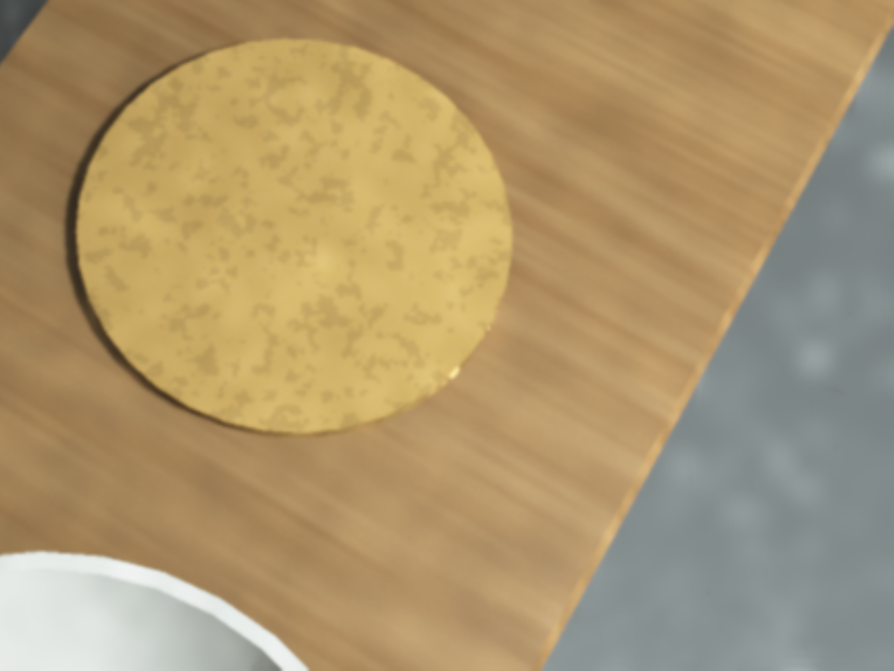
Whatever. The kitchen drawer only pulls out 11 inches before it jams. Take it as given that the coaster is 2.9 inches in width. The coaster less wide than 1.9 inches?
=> No.
